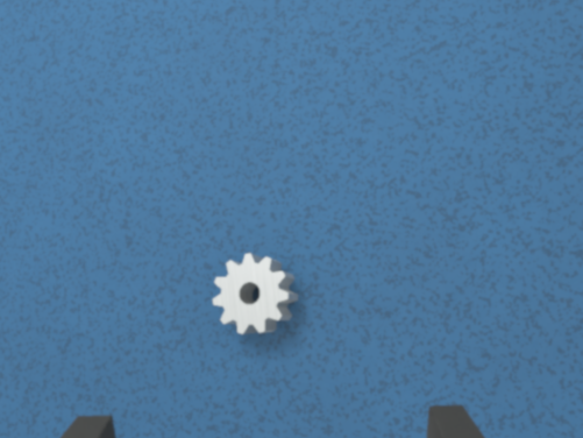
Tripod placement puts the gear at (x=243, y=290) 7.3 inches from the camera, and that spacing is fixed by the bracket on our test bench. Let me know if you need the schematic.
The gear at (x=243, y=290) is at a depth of 7.3 inches.
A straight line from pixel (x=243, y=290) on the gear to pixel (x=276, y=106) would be 3.4 inches long.
